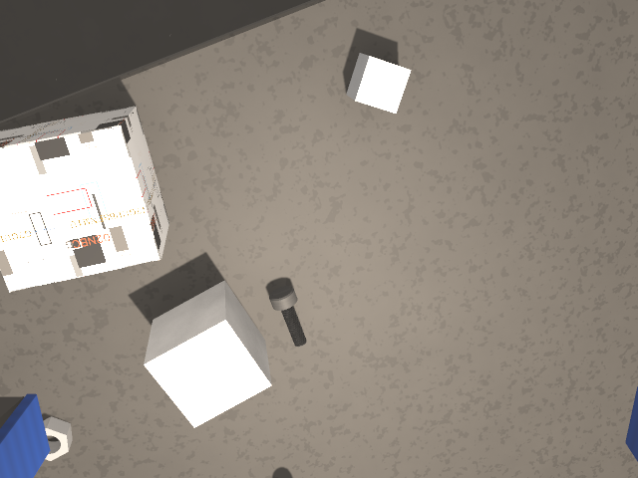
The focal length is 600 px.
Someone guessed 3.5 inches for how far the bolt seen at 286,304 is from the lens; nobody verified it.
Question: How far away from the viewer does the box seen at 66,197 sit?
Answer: 13 inches from the camera.

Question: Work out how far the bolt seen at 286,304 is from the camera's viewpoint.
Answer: It's roughly 16.8 inches from the lens.

